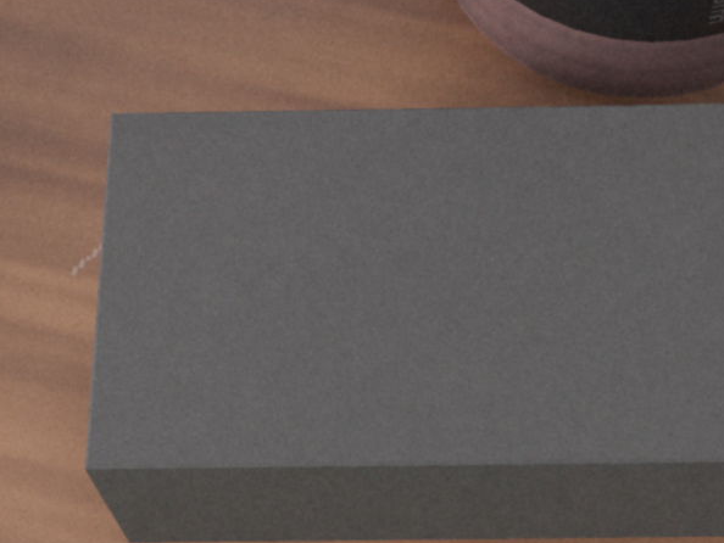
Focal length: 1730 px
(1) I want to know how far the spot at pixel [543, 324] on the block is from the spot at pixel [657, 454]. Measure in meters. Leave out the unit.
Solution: 0.019
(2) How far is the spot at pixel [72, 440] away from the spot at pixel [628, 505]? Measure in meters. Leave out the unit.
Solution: 0.072
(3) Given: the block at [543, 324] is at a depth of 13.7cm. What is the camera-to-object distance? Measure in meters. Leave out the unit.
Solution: 0.137
